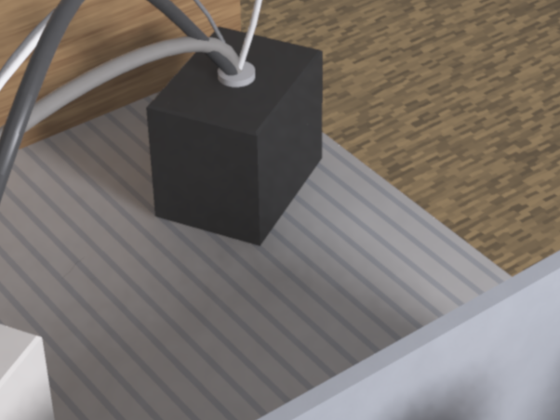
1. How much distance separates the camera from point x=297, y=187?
approx. 47 inches
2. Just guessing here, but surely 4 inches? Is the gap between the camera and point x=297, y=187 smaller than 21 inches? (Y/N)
N
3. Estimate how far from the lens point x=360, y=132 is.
approx. 111 inches
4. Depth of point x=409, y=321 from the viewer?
approx. 42 inches
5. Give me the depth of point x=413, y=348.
approx. 32 inches
